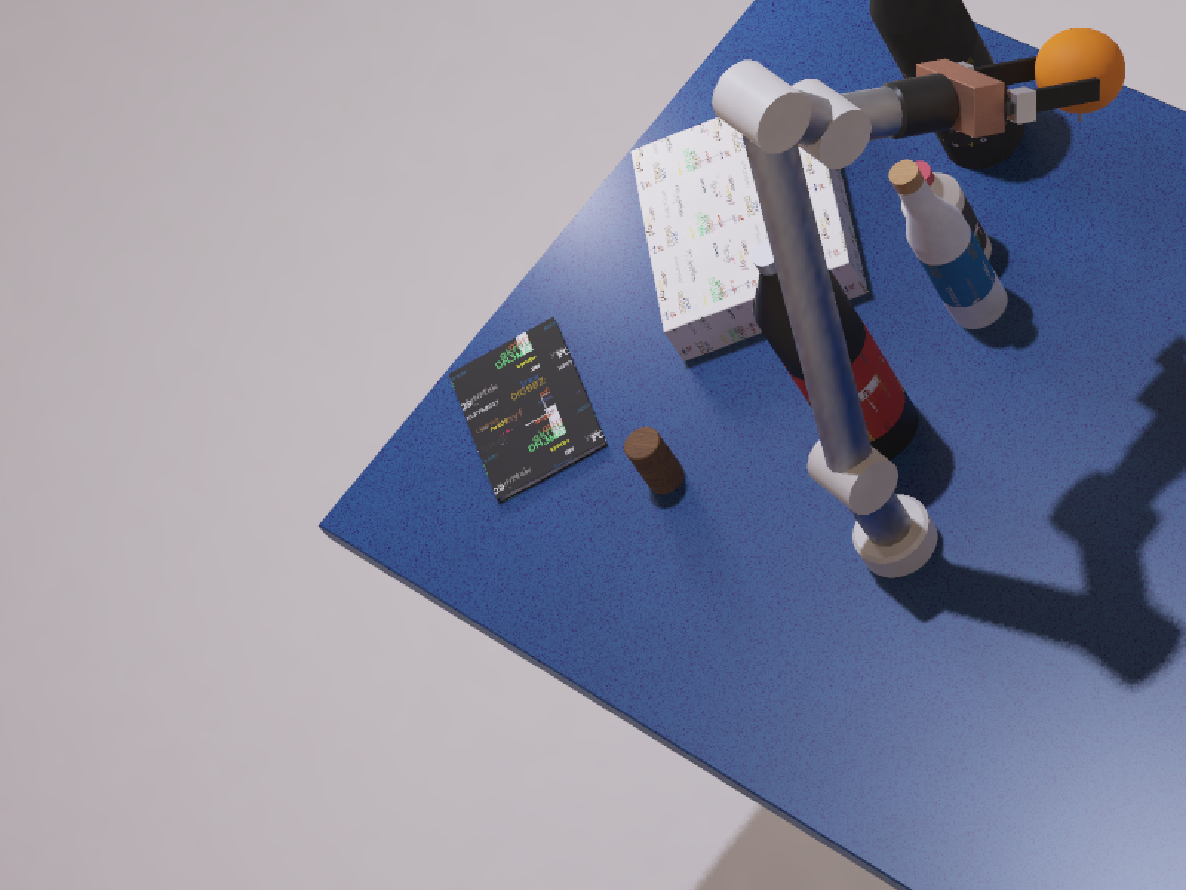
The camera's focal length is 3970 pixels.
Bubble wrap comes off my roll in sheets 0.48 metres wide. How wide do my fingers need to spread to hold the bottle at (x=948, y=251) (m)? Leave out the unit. 0.06
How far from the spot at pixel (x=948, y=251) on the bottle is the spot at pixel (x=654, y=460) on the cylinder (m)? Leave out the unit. 0.37
